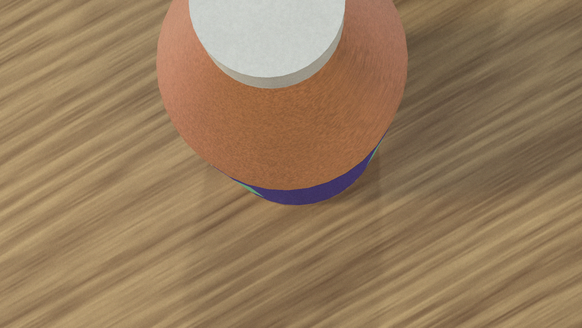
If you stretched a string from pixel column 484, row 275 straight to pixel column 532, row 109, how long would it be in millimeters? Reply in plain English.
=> The segment joining pixel column 484, row 275 and pixel column 532, row 109 has a length of 69 millimeters.
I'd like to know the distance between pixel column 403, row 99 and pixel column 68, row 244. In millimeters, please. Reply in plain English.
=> A string stretched from pixel column 403, row 99 to pixel column 68, row 244 would measure 146 millimeters.
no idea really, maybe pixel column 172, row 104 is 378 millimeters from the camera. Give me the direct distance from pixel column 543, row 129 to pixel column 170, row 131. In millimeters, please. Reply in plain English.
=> In the real scene, pixel column 543, row 129 and pixel column 170, row 131 are separated by 148 millimeters, point to point.
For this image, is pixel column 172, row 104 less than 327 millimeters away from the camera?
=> yes
